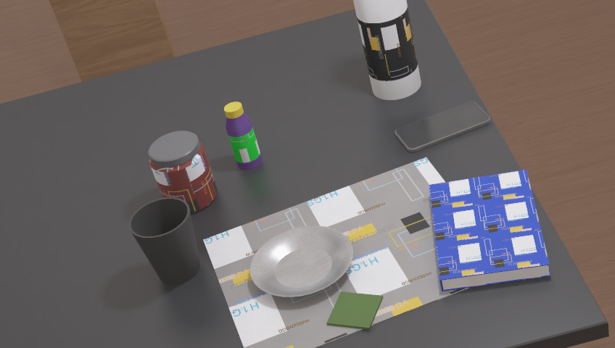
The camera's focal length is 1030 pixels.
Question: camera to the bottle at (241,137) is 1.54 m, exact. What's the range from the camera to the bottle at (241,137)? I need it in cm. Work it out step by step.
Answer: Depth = 154.0 cm (from the question)
So the depth is 154.0 cm.
